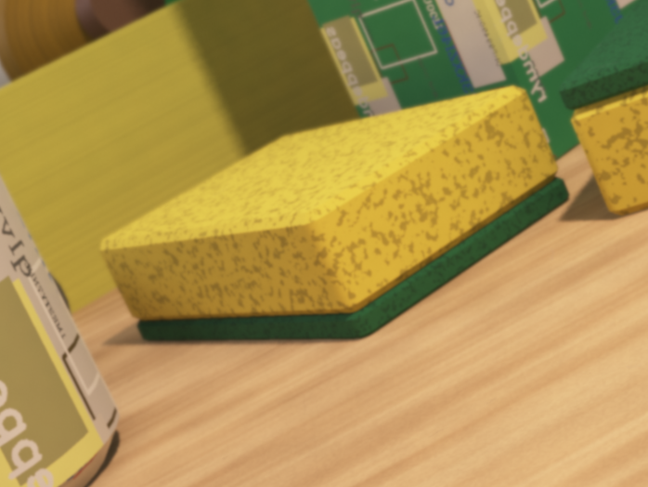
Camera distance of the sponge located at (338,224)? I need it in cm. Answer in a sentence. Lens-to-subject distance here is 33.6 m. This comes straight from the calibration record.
That 33.6 m doesn't fit this picture. I'd estimate 33.6 centimeters.

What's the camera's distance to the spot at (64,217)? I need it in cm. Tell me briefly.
51.1 centimeters or so.

